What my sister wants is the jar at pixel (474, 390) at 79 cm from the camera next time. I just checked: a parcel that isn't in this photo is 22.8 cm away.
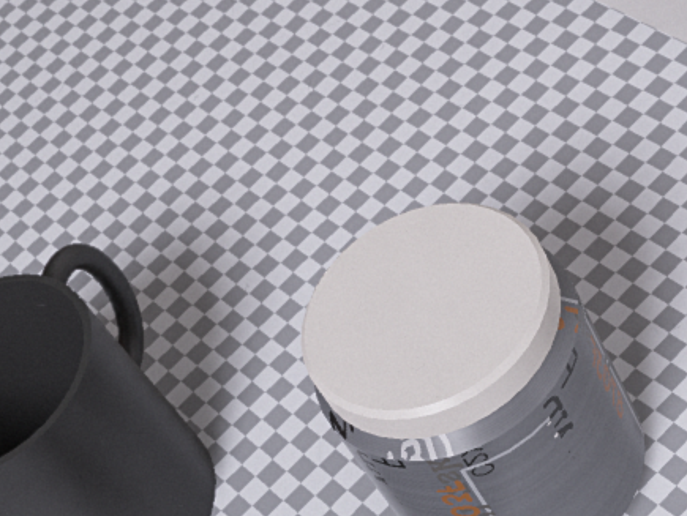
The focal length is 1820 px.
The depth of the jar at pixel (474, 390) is 53 cm.
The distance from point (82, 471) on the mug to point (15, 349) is 8.1 cm.
